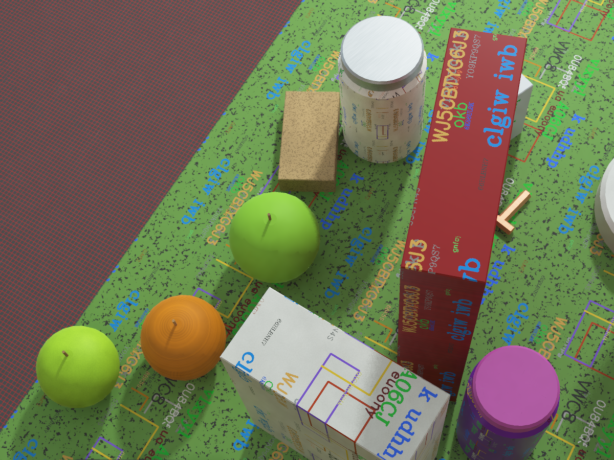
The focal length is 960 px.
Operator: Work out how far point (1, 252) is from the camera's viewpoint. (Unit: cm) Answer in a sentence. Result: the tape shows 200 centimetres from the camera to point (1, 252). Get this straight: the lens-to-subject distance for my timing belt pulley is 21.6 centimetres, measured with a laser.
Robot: It's 200 centimetres away.
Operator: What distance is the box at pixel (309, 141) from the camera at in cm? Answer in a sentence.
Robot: The depth is 95.2 centimetres.
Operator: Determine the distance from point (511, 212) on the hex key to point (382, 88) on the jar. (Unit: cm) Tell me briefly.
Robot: 18.8 centimetres
